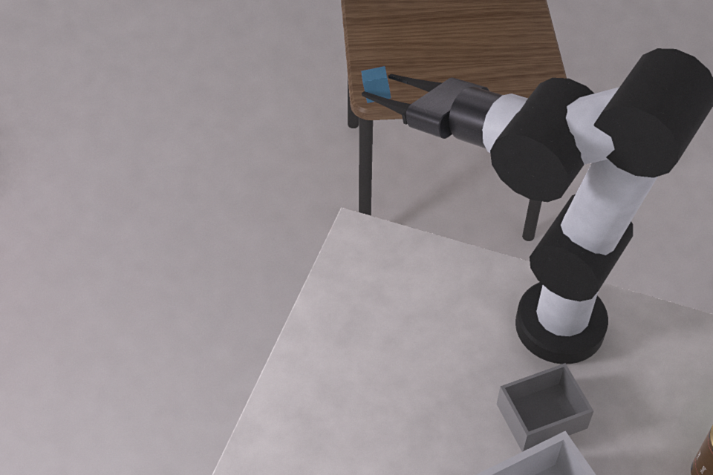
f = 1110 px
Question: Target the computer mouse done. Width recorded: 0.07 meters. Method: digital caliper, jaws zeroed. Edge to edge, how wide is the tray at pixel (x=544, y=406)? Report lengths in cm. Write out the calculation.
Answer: Depth ≈ 150.3 cm
Endpoints: (506, 421), (583, 393)
Apparent size = sqrt((583 - 506)^2 + (421 - 393)^2) = 82 px
Physical size = depth * apparent size / focal length = 150.3 * 82 / 1110 = 11.1 cm
